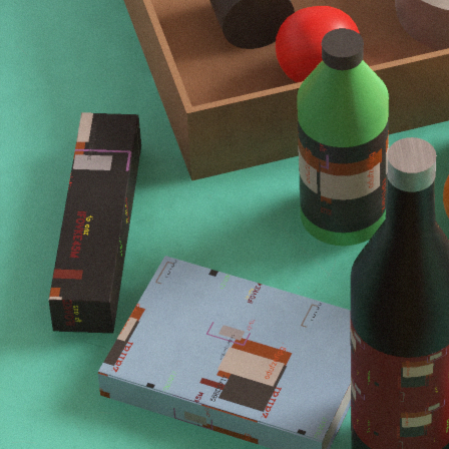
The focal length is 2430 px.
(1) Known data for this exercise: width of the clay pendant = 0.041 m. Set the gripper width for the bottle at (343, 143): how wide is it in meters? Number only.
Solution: 0.07
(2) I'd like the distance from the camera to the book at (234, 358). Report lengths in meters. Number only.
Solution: 1.73
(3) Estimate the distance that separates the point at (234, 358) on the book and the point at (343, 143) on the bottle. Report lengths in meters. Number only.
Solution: 0.17
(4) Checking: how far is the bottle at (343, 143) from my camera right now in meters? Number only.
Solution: 1.76
